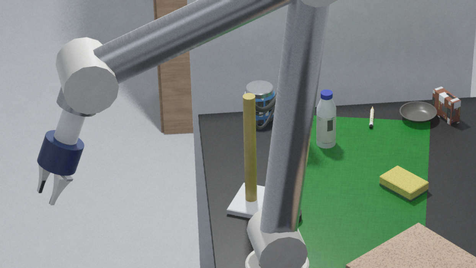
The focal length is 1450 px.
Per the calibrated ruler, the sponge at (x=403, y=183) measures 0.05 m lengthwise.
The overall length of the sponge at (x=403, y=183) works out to 0.05 m.
